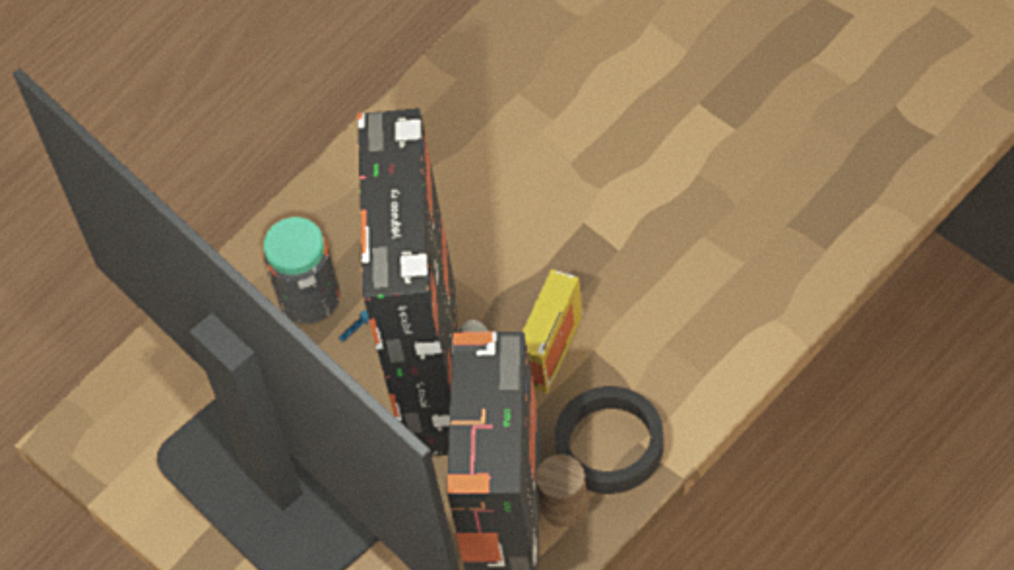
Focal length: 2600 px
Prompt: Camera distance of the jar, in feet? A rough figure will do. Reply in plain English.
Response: It's 8 feet away.

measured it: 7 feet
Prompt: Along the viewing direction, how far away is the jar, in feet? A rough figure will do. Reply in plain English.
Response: 7 feet, as you mentioned.

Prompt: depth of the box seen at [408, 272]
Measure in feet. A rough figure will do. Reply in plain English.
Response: The depth is 6 feet.

